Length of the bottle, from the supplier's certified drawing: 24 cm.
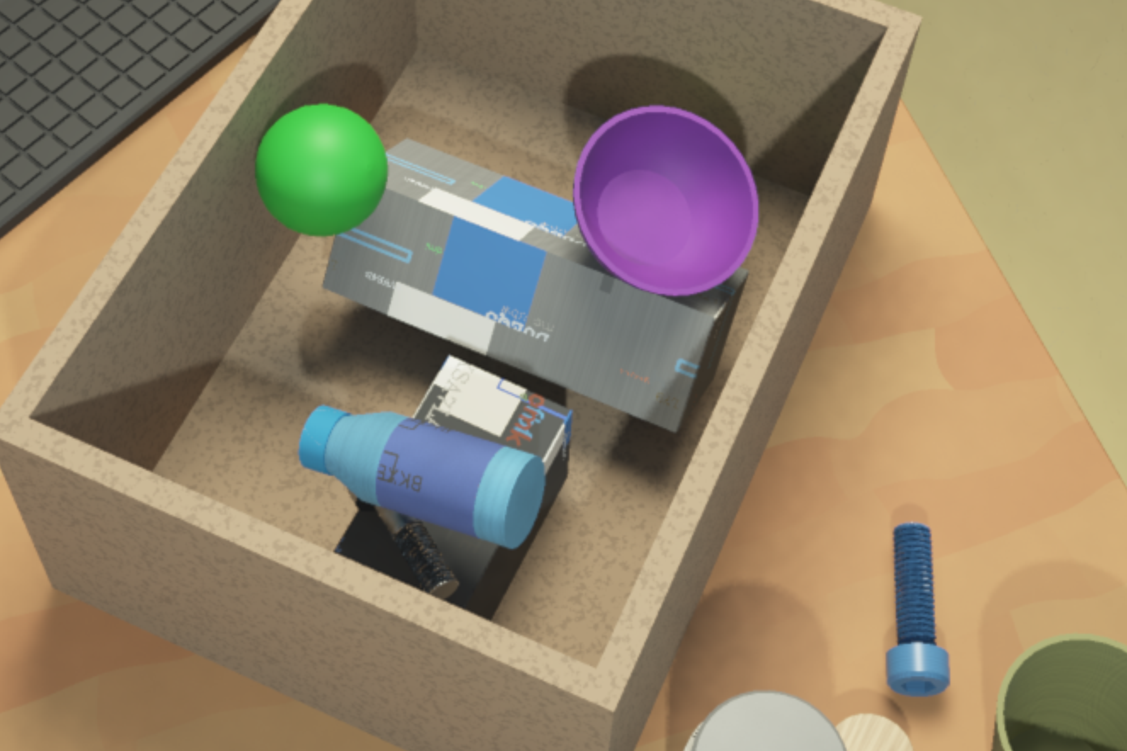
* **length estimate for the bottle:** 24 cm
